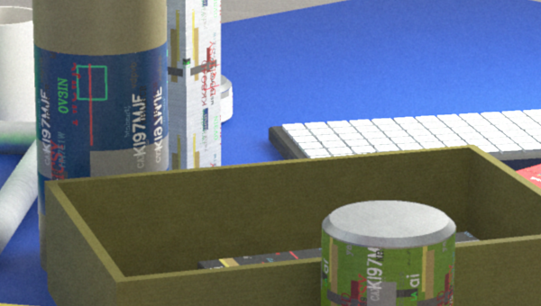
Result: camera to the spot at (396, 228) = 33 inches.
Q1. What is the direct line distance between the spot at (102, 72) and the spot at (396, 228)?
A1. Straight line: 8.5 inches.

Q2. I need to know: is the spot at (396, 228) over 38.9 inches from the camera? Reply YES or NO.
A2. NO

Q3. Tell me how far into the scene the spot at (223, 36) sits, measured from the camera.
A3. The depth is 61.4 inches.

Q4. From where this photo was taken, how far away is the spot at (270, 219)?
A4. The camera is 40.6 inches from the spot at (270, 219).

